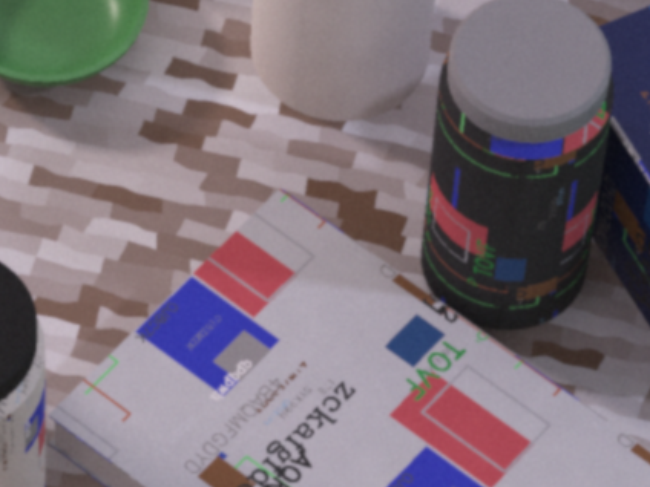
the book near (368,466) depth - 209 cm
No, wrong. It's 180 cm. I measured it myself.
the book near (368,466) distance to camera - 180 cm
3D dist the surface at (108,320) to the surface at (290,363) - 7 cm
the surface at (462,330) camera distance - 183 cm
